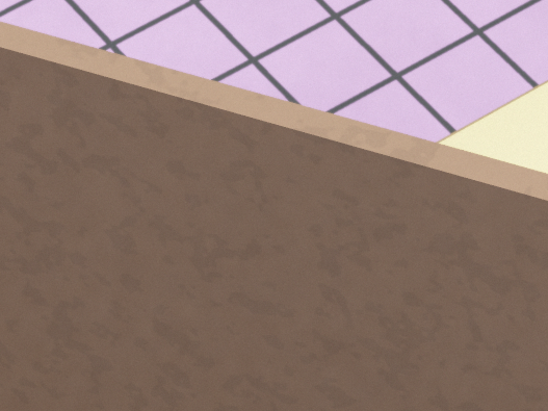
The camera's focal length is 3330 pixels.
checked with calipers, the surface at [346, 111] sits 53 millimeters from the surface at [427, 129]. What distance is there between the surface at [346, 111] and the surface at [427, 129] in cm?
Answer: 5.3 cm.
